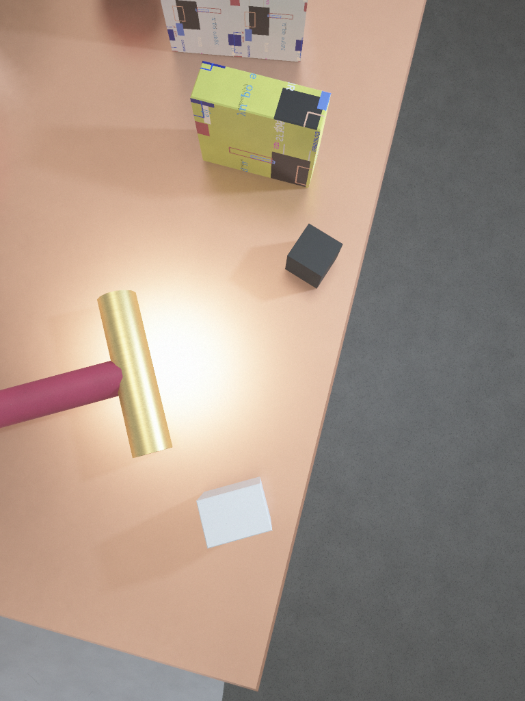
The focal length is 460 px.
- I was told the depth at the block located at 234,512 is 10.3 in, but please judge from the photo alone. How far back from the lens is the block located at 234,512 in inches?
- 10.8 in
